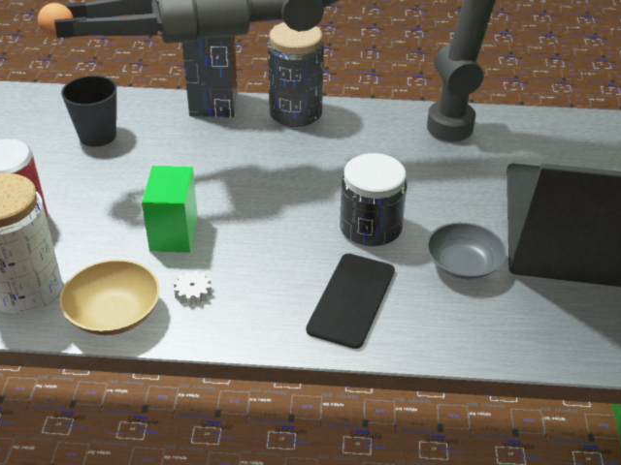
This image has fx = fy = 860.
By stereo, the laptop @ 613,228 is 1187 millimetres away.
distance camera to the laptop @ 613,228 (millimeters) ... 1187
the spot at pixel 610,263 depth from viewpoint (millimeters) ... 1256
